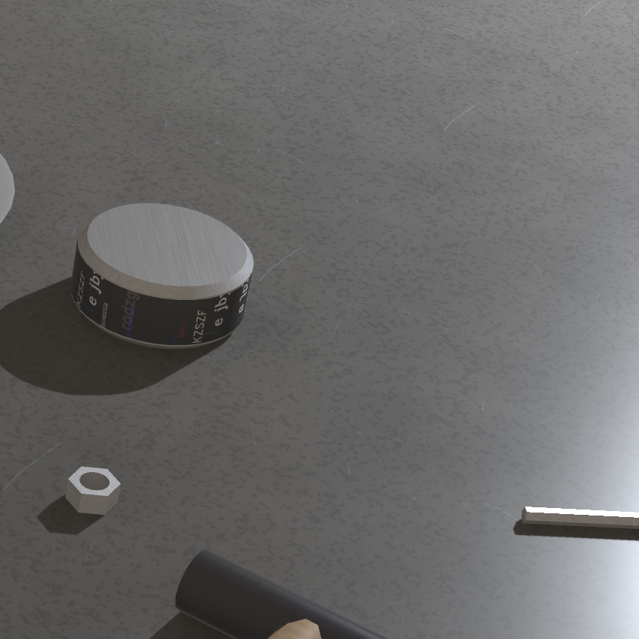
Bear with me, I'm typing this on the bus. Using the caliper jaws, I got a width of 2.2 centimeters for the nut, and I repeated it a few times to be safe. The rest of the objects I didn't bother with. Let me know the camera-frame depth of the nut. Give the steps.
Physical span ~ 2.2 cm (as stated)
Edges: (67, 488), (118, 493)
Span in pixels = sqrt((118 - 67)**2 + (493 - 488)**2) = 51 px
Focal length ~ 2280 px
Depth = focal length * physical span / span in pixels = 2280 * 2.2 / 51 = 98.4 cm
